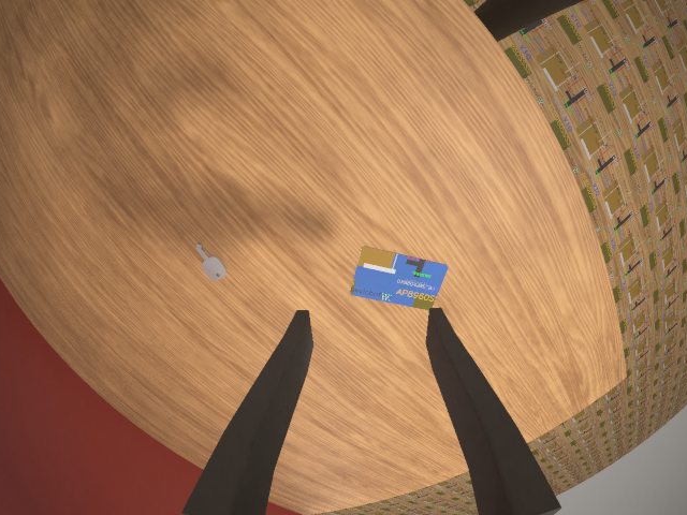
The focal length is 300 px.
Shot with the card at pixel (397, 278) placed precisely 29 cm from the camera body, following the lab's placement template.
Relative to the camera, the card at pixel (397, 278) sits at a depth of 29 cm.
